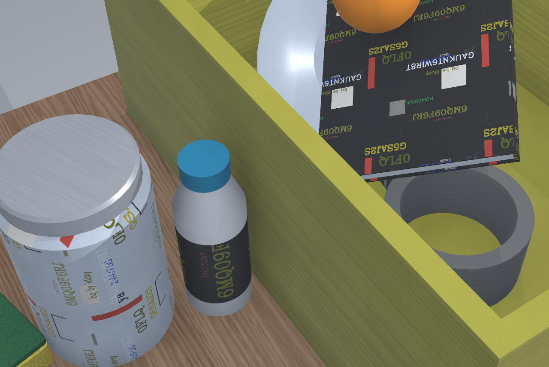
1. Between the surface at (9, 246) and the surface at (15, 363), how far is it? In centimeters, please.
9 cm
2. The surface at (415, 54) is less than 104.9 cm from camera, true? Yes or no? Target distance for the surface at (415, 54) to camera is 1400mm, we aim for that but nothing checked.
yes
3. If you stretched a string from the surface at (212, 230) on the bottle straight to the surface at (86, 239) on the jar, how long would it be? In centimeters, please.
8.1 cm
